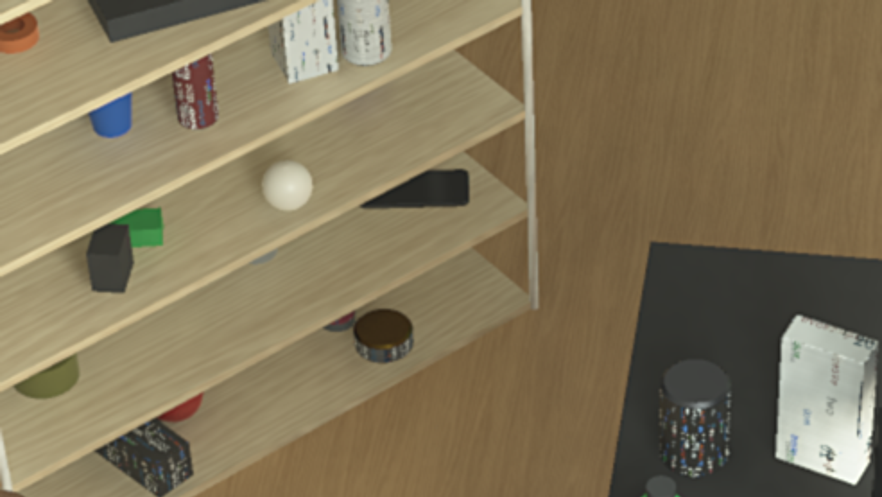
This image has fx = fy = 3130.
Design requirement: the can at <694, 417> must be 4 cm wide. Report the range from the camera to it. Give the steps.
Actual size ≈ 7.1 cm
Edge pixels: (660, 418), (728, 418)
Size in pixels = 728 − 660 = 68 px
Distance from the camera = focal length × actual size / size in pixels = 3130 × 7.1 / 68 = 326.8 cm
